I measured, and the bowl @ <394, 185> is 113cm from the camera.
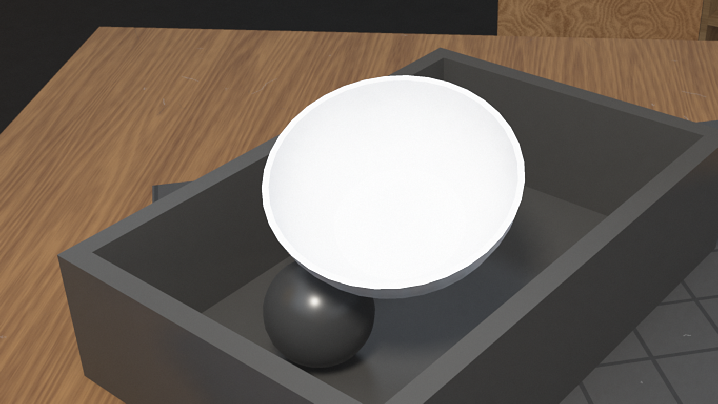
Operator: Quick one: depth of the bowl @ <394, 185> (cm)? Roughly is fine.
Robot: 113cm.
